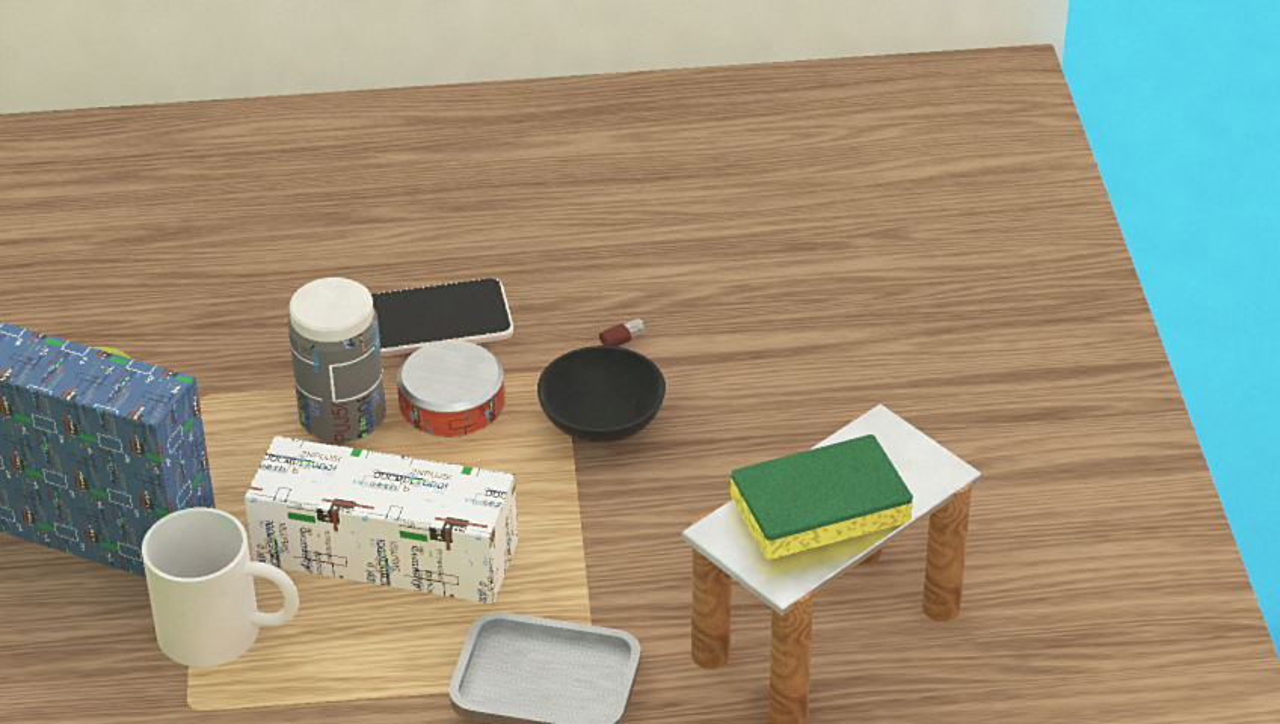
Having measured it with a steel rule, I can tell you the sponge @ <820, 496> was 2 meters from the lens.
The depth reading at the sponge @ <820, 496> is 2 meters.
